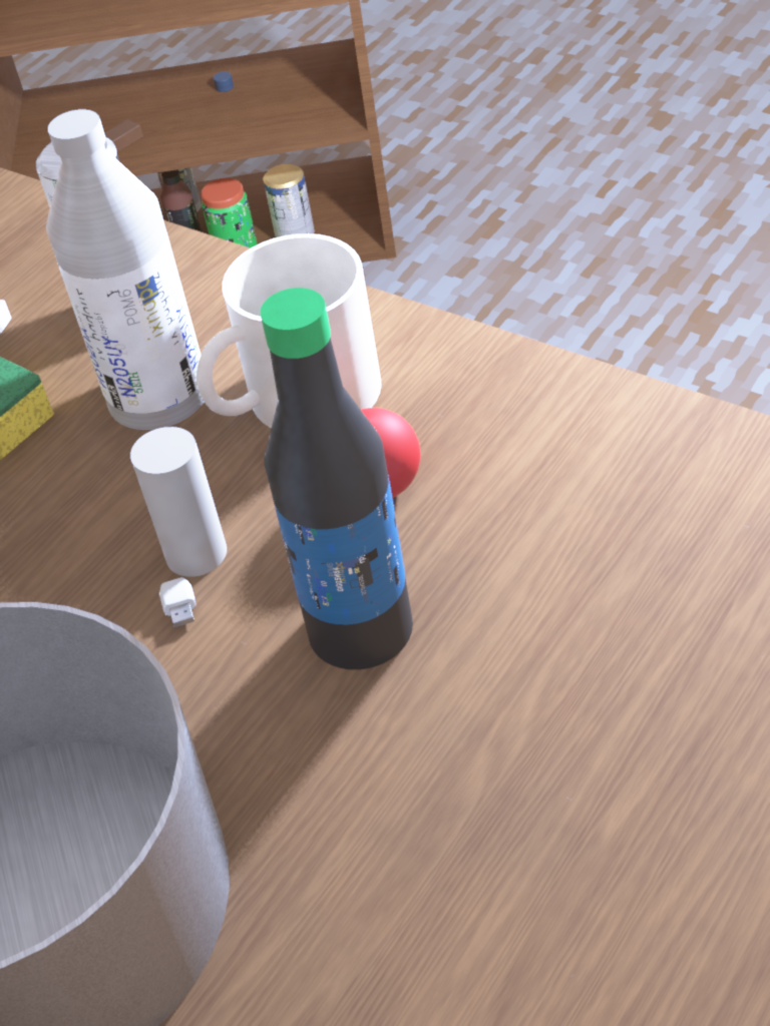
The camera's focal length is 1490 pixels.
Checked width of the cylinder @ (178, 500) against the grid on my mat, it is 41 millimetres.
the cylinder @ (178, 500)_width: 41 millimetres.
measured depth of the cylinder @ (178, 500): 958 millimetres.
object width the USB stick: 21 millimetres.
